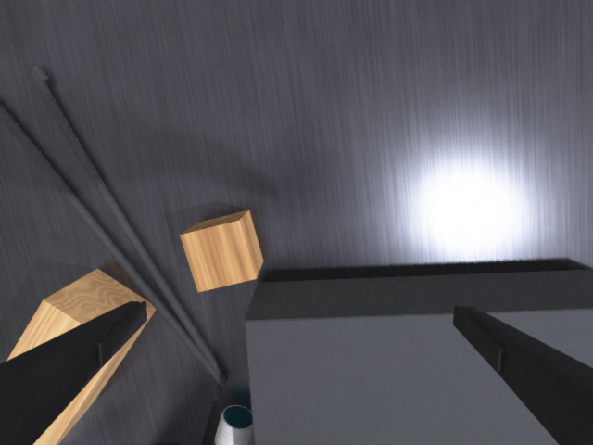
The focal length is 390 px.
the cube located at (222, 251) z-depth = 24.4 cm
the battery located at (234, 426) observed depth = 28.5 cm
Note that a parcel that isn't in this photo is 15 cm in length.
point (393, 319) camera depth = 22.1 cm
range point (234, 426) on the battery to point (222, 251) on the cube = 13.9 cm
